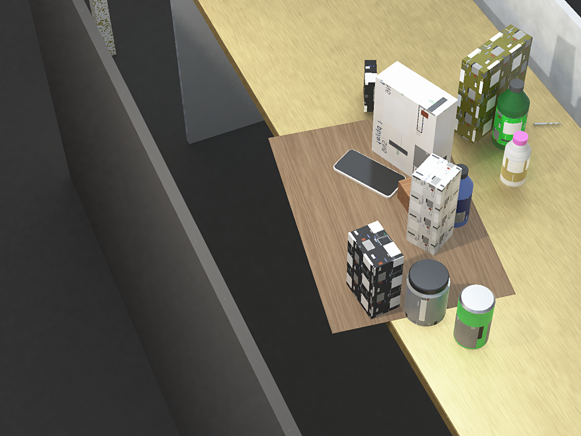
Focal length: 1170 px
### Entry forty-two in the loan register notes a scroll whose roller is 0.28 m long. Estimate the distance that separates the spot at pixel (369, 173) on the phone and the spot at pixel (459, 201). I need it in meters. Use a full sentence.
The direct distance between the spot at pixel (369, 173) on the phone and the spot at pixel (459, 201) works out to 0.23 m.

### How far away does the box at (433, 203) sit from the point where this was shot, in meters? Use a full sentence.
Along the camera's viewing axis, the box at (433, 203) is 2.22 m out.

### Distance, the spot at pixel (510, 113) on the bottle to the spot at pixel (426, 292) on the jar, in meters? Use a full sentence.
From the spot at pixel (510, 113) on the bottle to the spot at pixel (426, 292) on the jar it is 0.5 m.

